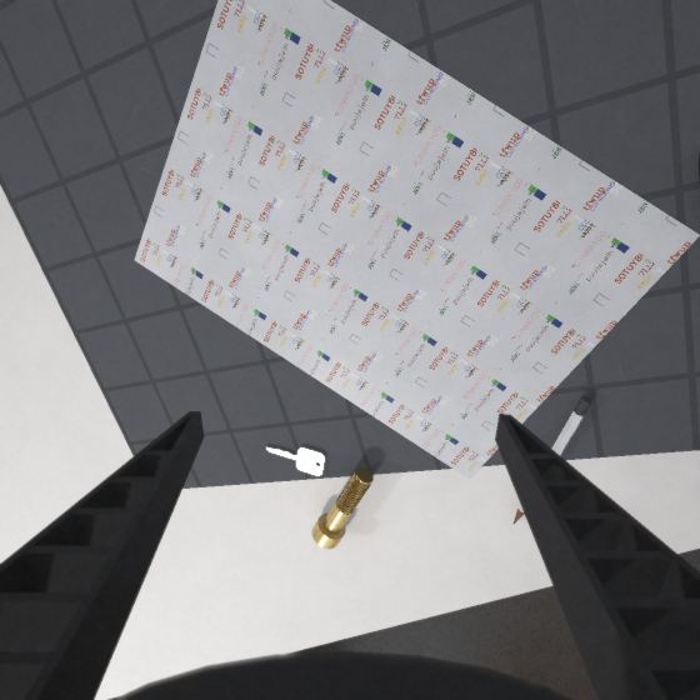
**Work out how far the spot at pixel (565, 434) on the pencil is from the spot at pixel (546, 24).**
0.23 m

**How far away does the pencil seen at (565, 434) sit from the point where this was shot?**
0.32 m

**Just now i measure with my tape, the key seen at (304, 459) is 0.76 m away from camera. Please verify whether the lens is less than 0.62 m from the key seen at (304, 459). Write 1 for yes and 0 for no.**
0

